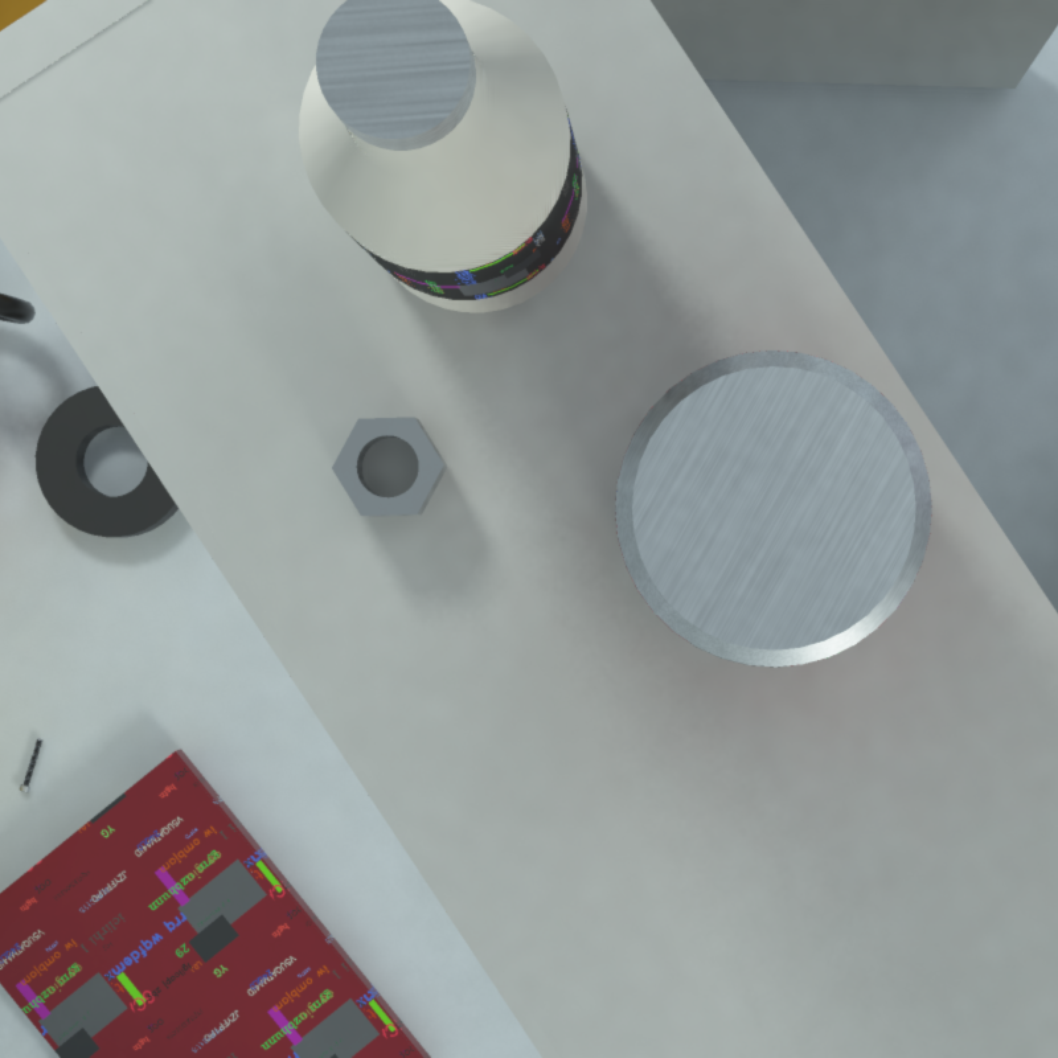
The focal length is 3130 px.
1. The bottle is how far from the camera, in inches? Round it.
25in
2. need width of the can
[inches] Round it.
3in
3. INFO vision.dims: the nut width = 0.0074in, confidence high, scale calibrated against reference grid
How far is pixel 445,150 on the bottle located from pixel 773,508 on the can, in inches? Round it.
5in
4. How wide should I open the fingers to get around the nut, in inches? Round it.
Roughly 1in. The 0.0074in figure must have the wrong number or unit.
